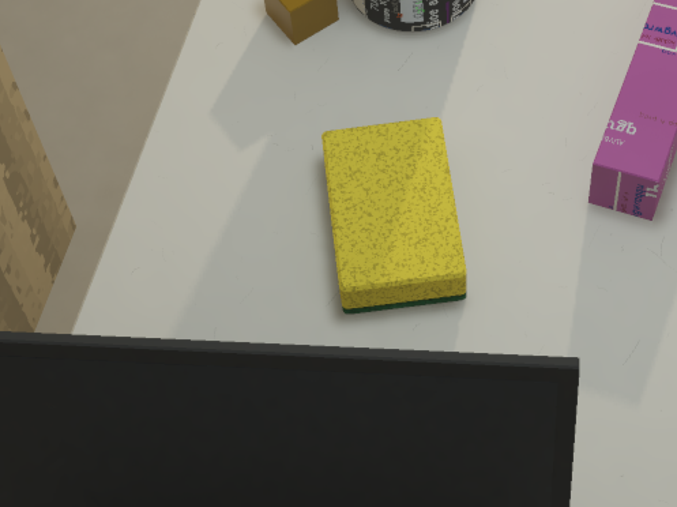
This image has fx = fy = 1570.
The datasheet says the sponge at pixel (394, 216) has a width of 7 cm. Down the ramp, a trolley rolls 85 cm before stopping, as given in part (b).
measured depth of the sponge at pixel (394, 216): 88 cm
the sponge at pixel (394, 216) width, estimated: 7 cm
